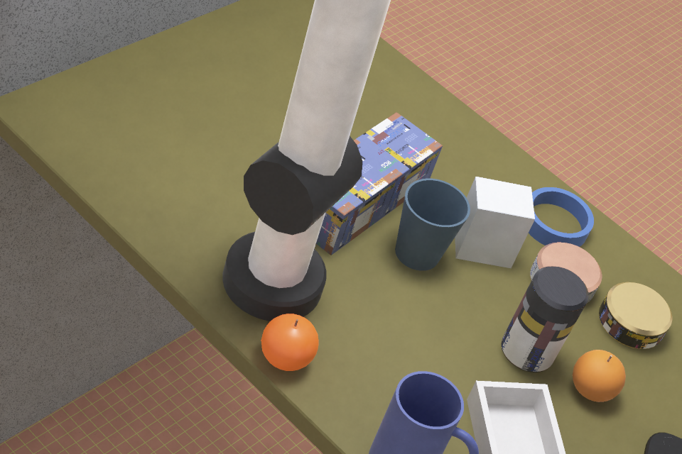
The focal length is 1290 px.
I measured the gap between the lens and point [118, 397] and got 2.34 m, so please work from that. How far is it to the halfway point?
1.17 m

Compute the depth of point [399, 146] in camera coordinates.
about 1.62 m

